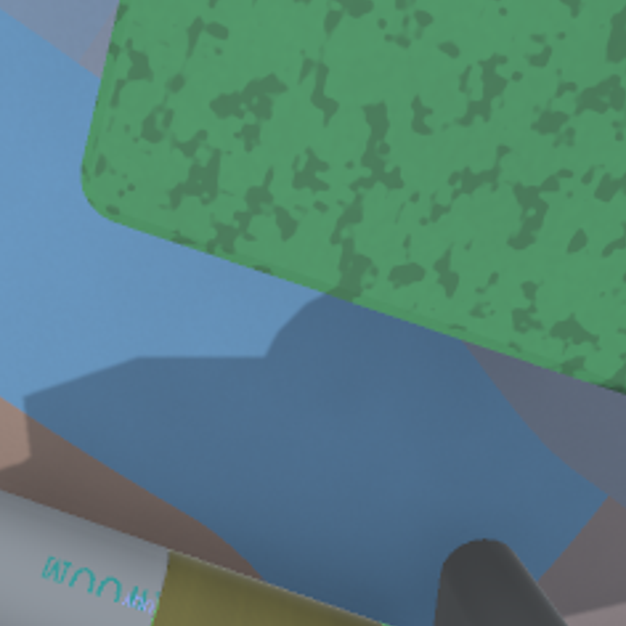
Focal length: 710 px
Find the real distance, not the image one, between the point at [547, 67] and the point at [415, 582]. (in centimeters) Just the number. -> 8.1
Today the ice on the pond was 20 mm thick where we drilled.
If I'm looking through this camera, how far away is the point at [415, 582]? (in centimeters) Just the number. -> 11.1
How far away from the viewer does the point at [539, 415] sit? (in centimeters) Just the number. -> 10.7
